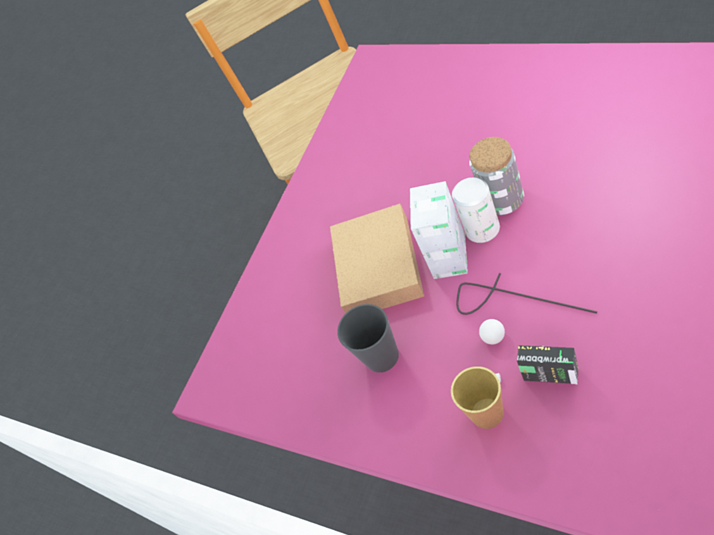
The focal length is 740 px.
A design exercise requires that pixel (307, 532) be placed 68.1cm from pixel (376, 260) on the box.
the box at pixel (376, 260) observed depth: 141.6cm.
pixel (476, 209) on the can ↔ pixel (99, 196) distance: 239.4cm.
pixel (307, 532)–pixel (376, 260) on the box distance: 71.6cm.
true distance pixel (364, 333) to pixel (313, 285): 20.4cm.
